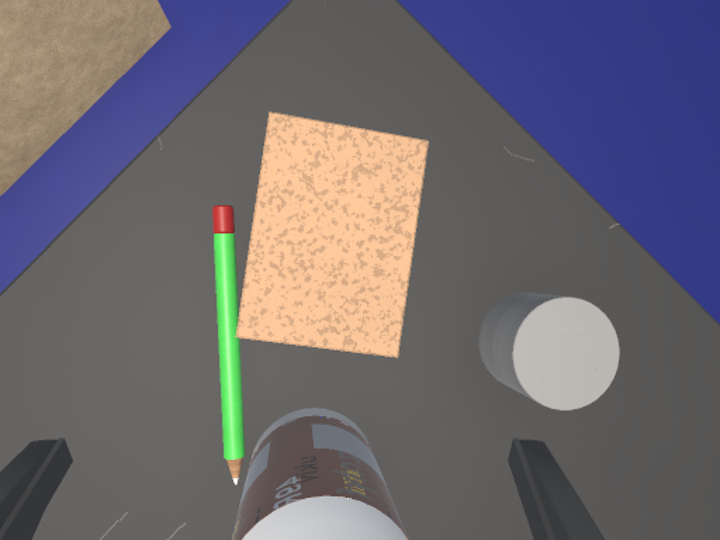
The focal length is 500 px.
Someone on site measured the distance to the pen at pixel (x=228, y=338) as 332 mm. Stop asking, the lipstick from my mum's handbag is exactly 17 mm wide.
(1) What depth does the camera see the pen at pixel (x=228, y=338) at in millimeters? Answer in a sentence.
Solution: The stated value is 332 mm.
